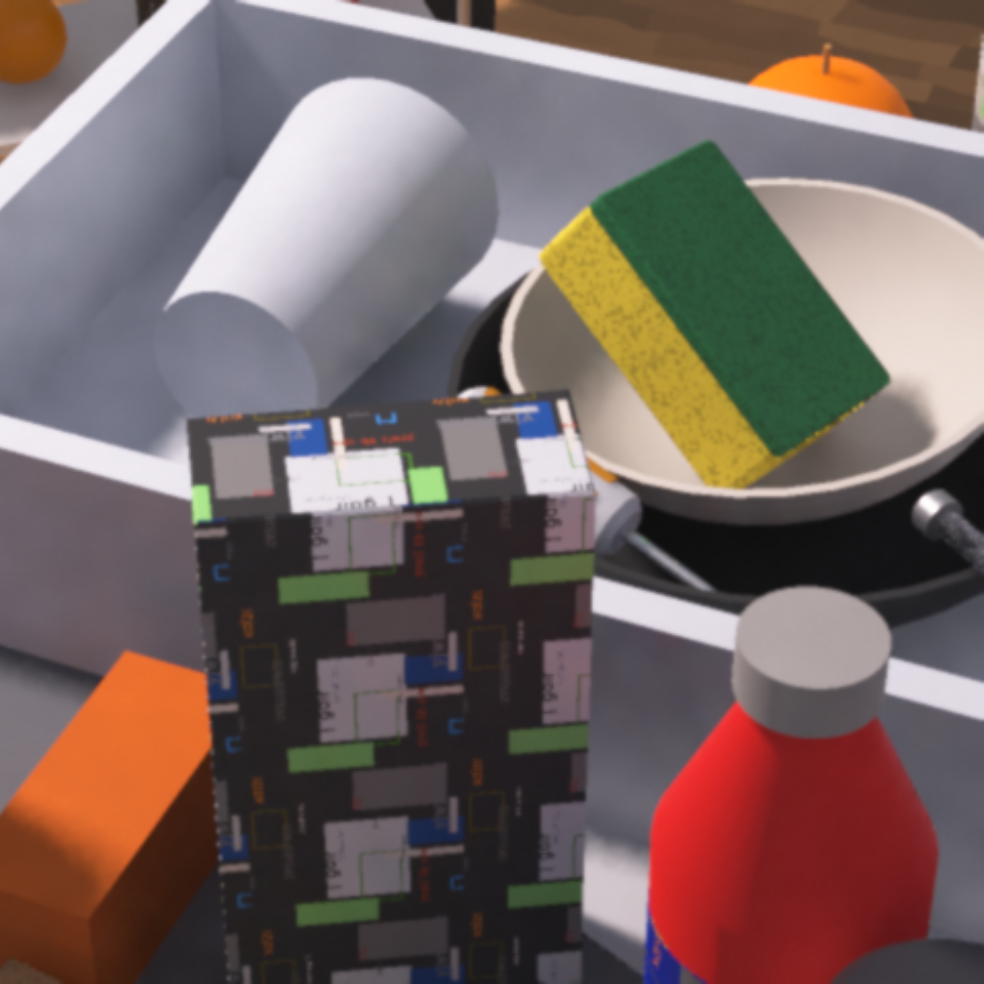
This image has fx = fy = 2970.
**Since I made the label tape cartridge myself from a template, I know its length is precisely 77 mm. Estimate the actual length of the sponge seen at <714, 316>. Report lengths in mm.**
Roughly 91 mm.

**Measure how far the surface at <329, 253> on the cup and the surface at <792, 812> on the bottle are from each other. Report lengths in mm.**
approx 350 mm

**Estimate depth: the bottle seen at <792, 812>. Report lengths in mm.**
It's 584 mm away.

